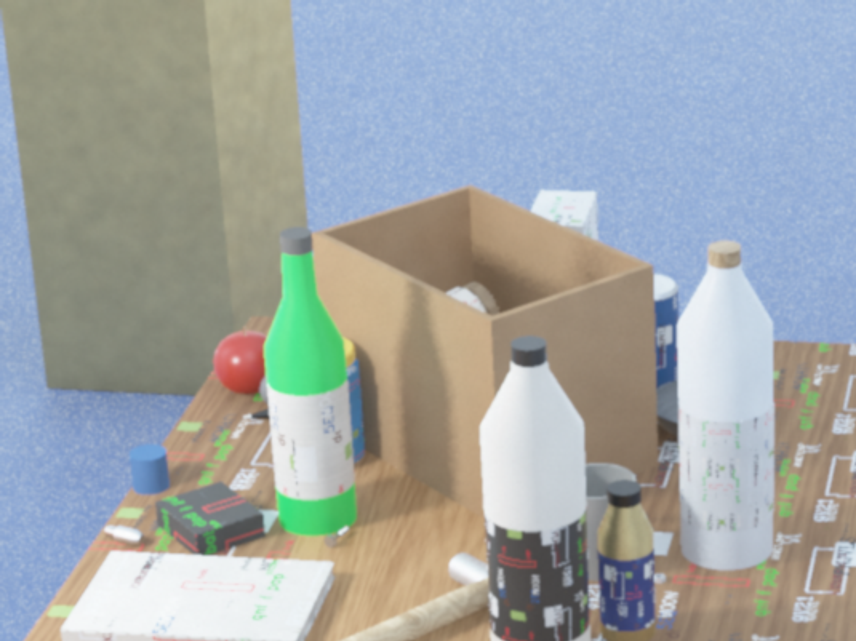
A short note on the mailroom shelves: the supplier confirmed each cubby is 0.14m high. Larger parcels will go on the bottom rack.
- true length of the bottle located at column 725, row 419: 0.32m
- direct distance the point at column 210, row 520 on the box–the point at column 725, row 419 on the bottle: 0.52m
